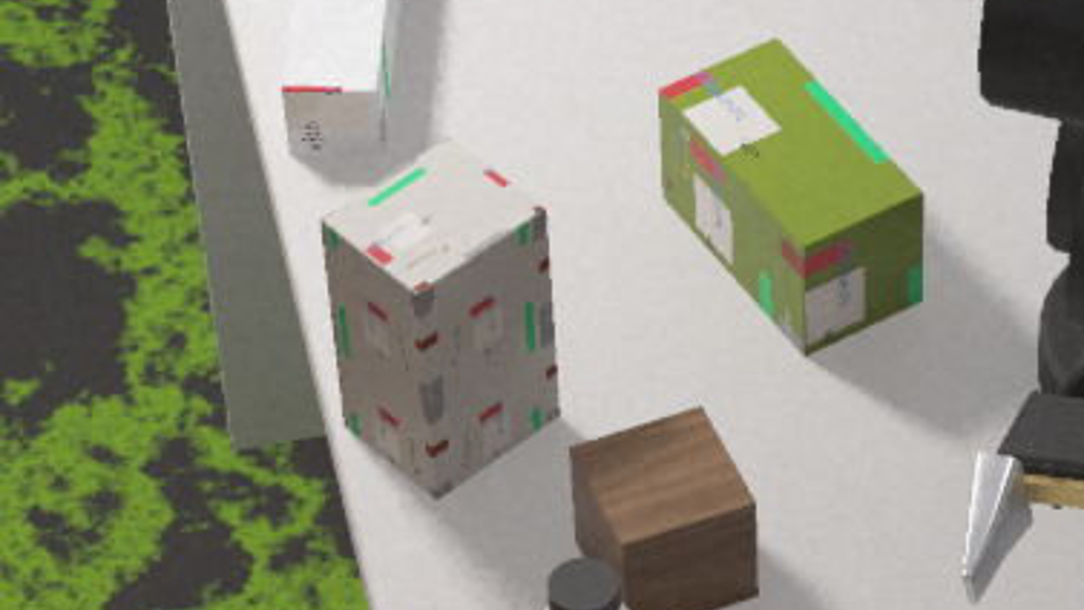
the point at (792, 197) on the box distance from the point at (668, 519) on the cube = 20 centimeters.
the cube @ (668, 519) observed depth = 206 centimeters.
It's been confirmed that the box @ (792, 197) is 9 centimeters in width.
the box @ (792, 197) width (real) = 9 centimeters.
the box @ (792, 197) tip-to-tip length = 14 centimeters.
